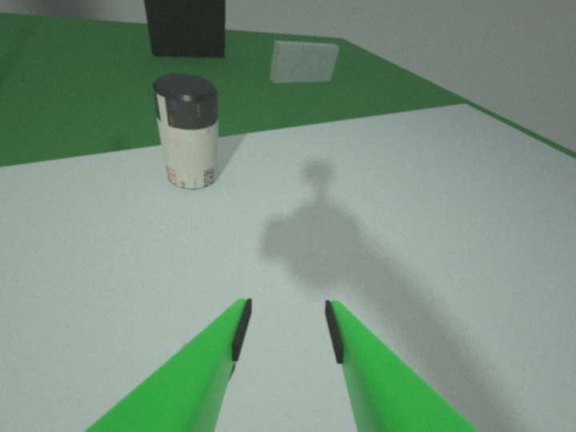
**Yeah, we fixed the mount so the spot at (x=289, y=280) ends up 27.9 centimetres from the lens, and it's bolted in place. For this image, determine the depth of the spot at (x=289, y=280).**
27.9 centimetres

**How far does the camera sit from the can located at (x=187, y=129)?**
28.4 centimetres

